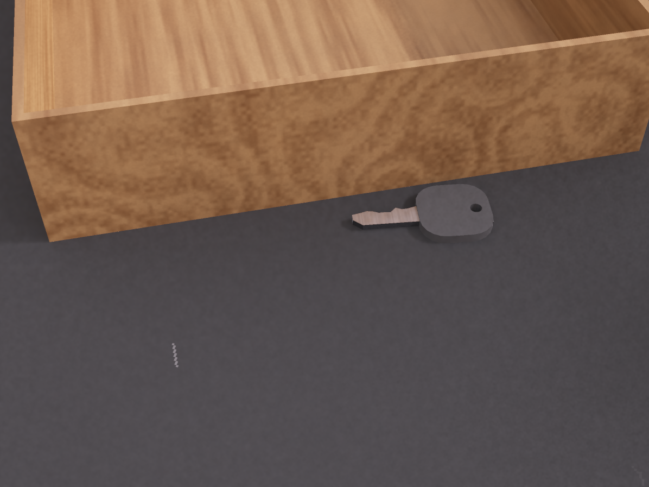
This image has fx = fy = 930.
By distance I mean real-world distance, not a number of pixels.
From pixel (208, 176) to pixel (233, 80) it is 7.3 centimeters.
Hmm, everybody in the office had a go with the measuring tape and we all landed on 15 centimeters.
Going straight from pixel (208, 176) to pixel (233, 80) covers 15 centimeters.
